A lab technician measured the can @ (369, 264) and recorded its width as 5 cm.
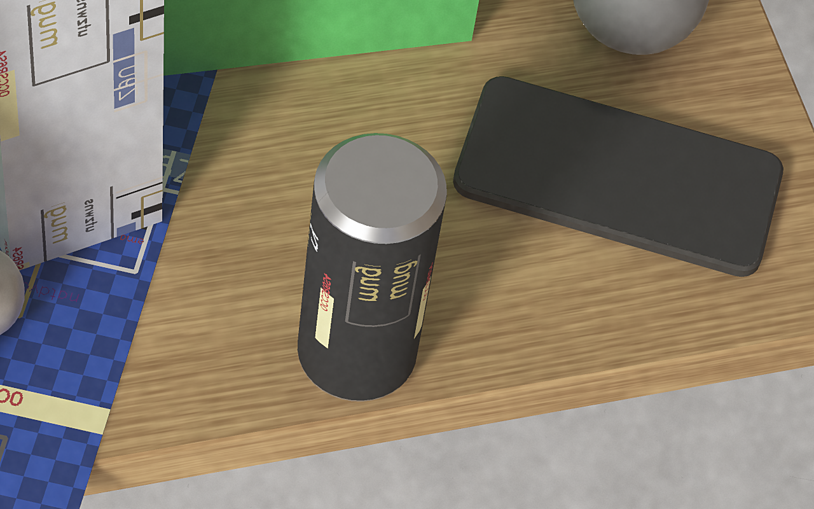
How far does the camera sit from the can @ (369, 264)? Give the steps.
True span = 5.0 cm (as stated)
Edges: (306, 255), (430, 278)
Span in the image = sqrt((430 - 306)^2 + (278 - 255)^2) = 126 px
Focal length ≈ 2350 px
Distance from the camera = focal length * true span / span in the image = 2350 * 5.0 / 126 = 93.3 cm
